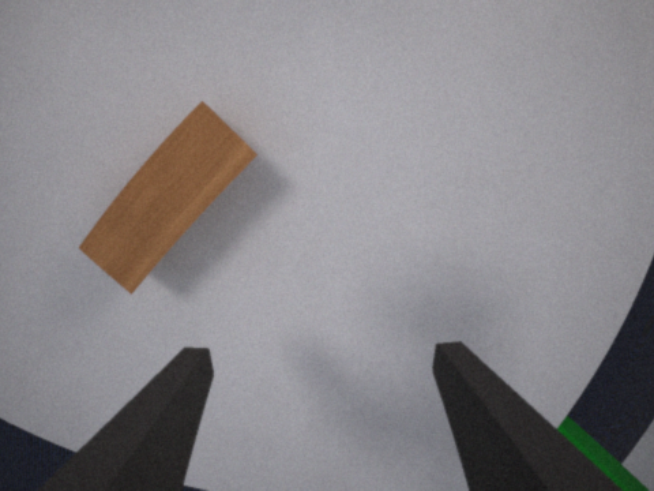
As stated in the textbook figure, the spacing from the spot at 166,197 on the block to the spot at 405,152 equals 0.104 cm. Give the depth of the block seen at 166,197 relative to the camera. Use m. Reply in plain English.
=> 0.114 meters, roughly.
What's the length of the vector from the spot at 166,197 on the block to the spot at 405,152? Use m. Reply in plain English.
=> About 0.104 meters, going by the photo. Is 0.104 cm a typo?
